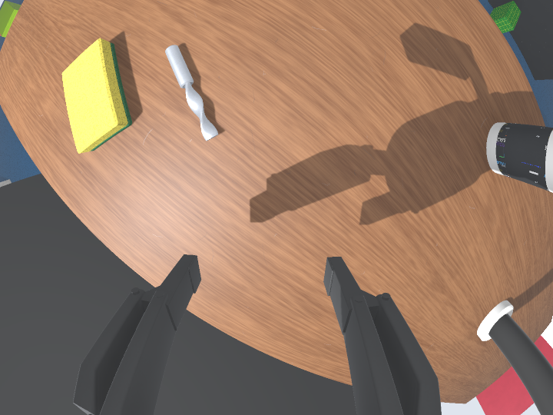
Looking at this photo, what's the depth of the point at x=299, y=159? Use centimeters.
~17.8 cm
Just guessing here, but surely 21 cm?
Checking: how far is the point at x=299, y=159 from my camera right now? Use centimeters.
~17.8 cm
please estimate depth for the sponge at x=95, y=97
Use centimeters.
~13.6 cm
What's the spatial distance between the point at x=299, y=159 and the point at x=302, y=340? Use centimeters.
~21.2 cm
